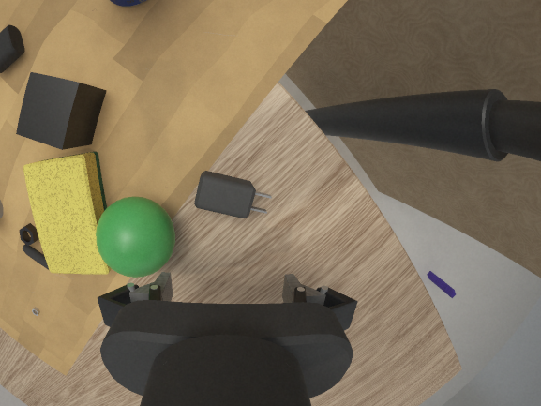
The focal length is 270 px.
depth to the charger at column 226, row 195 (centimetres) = 19
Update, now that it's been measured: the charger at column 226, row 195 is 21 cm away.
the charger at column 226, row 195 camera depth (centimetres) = 21
